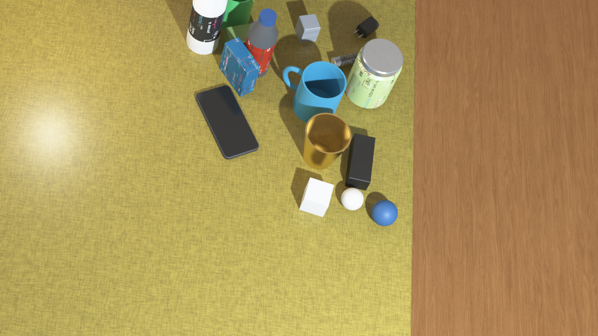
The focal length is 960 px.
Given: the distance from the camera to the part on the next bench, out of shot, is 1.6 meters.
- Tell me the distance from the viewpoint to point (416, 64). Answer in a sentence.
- Point (416, 64) sits 2.83 meters from the camera.
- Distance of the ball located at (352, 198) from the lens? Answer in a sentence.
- The camera is separated from the ball located at (352, 198) by 1.66 meters.
